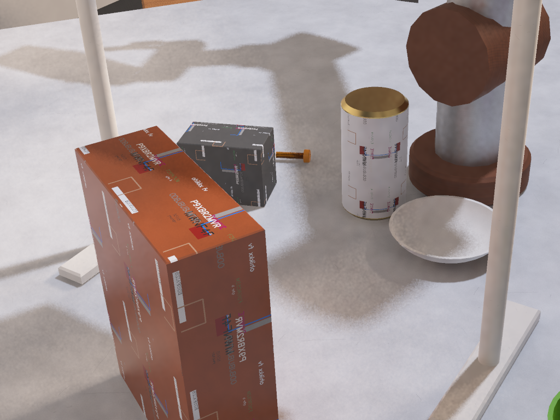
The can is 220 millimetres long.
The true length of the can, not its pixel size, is 220 millimetres.
